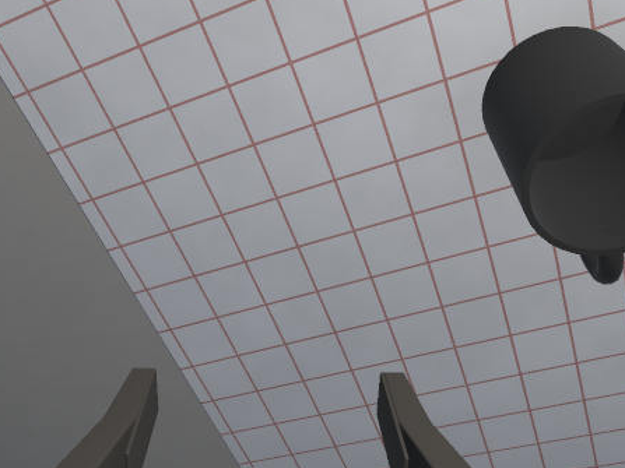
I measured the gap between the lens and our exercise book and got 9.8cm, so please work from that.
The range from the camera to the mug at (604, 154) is 32.6cm.
